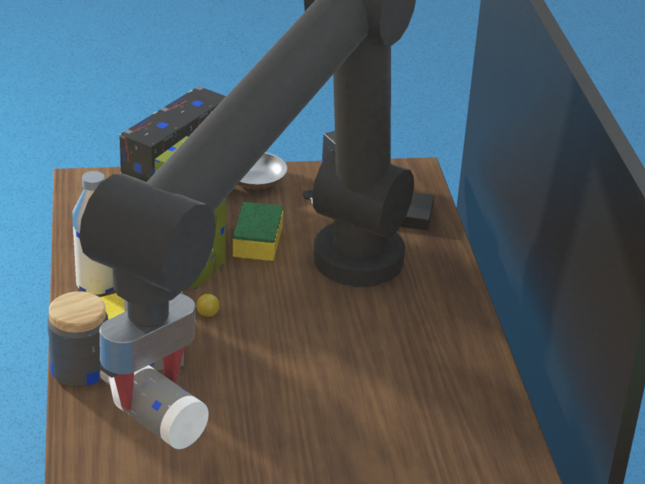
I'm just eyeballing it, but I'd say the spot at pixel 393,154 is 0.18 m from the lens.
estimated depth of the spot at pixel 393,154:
3.87 m
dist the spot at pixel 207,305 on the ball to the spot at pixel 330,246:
0.22 m
